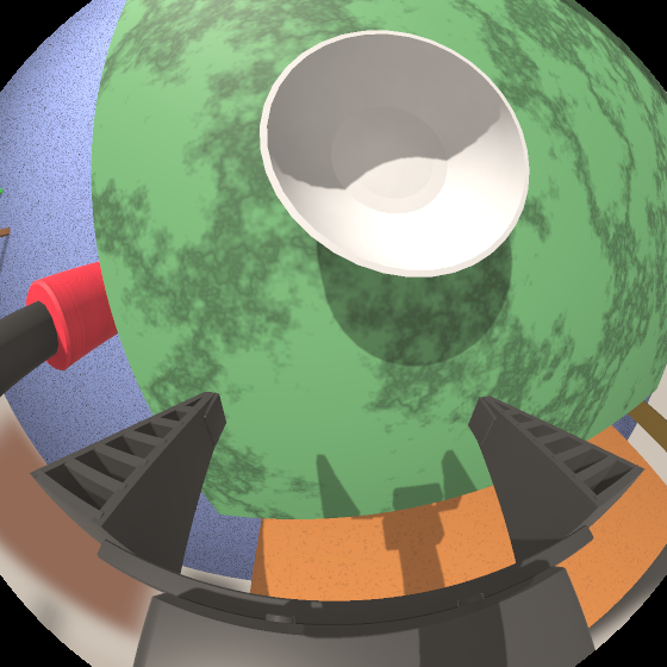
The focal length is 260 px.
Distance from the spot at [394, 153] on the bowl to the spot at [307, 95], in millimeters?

Just about 56 millimeters.

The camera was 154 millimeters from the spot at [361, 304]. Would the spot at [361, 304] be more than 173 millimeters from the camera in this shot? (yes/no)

no

